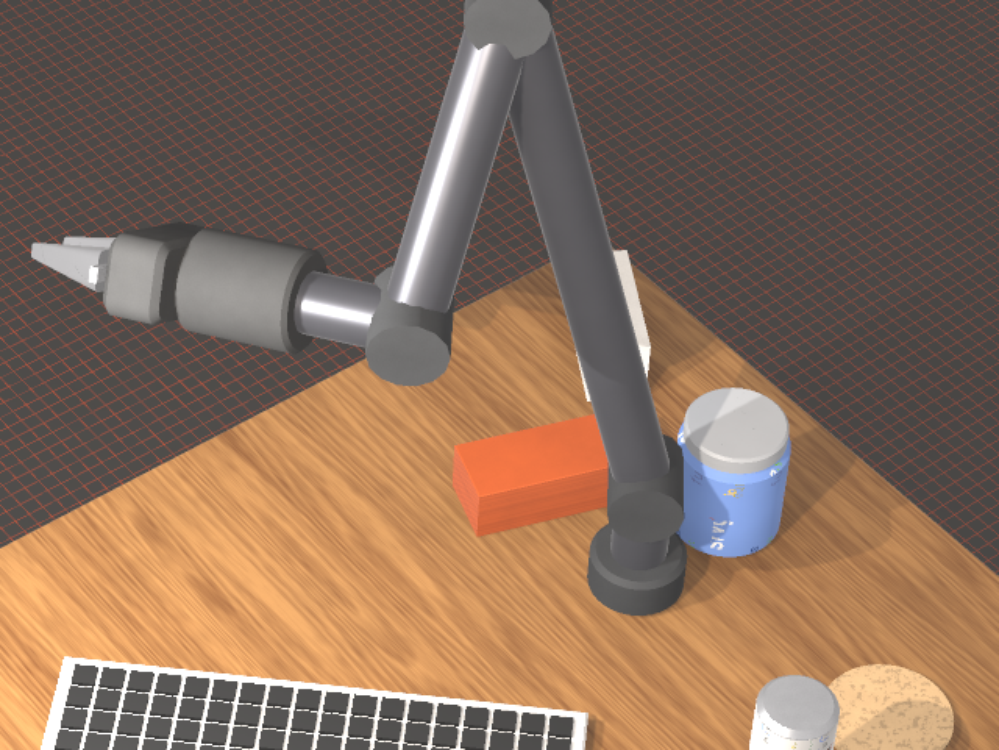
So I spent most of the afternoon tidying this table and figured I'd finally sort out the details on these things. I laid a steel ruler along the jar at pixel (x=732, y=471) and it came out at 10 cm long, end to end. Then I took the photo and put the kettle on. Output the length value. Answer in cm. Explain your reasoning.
Physical size = 10.0 cm (as stated)
Answer: 10.0 cm
